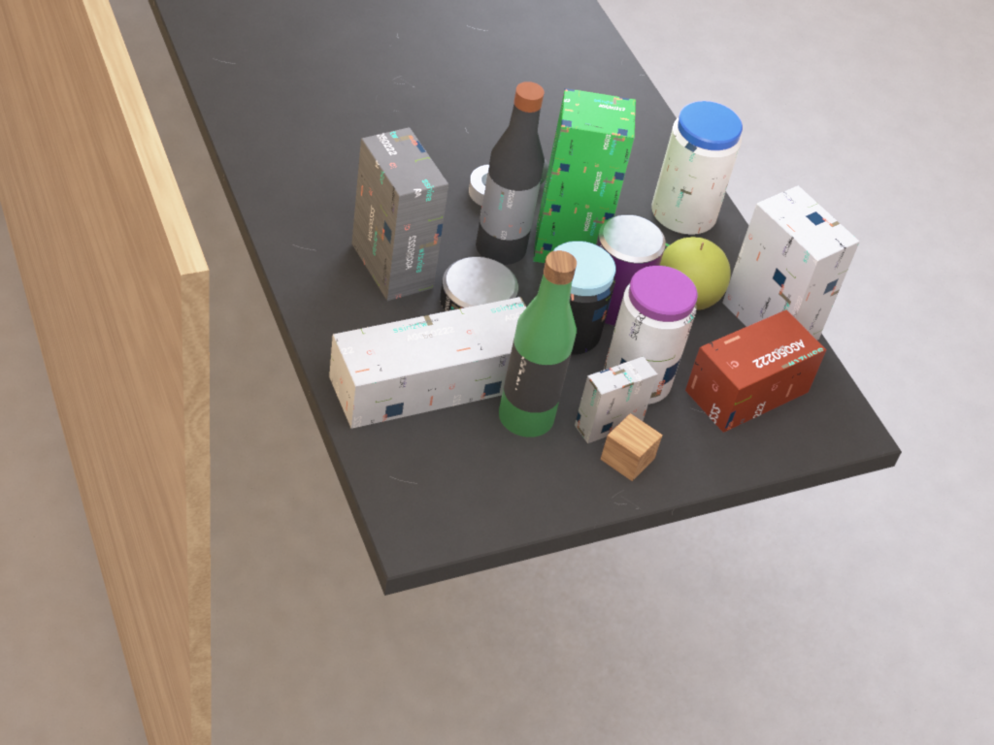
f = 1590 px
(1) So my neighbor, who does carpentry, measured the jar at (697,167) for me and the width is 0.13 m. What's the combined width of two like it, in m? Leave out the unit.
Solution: 0.26
